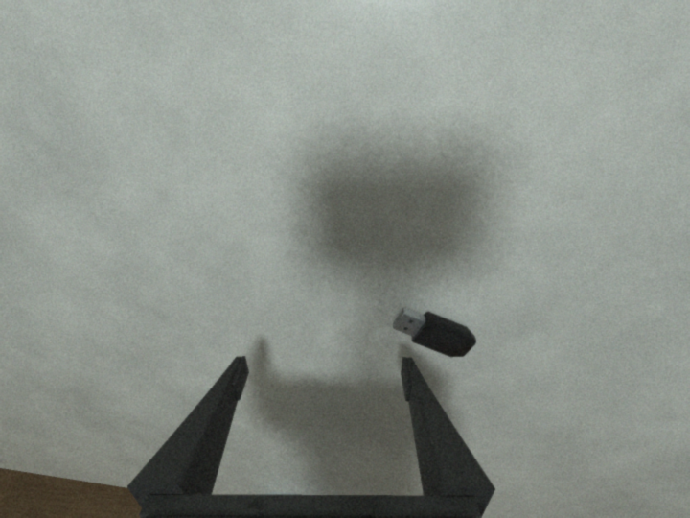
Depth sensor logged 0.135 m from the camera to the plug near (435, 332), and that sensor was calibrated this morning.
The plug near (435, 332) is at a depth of 0.135 m.
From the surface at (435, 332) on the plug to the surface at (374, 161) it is 0.077 m.
